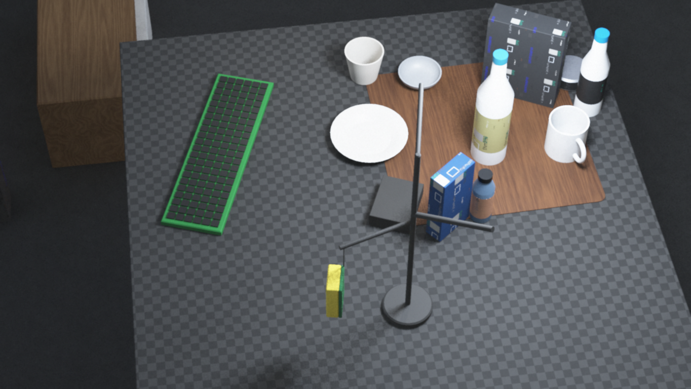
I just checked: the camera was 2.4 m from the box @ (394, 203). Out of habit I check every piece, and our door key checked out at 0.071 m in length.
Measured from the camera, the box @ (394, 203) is 2.4 m away.
